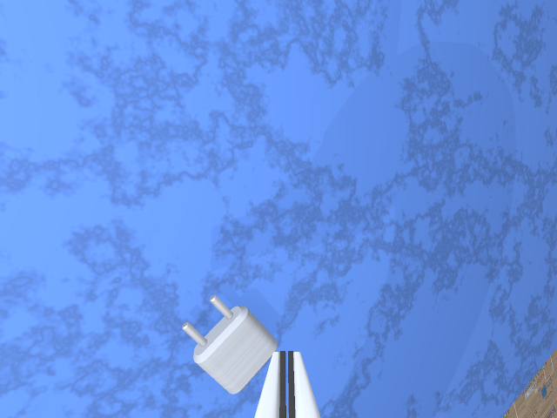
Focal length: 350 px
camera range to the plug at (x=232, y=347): 0.185 m
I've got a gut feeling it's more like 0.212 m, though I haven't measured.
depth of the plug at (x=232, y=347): 0.185 m
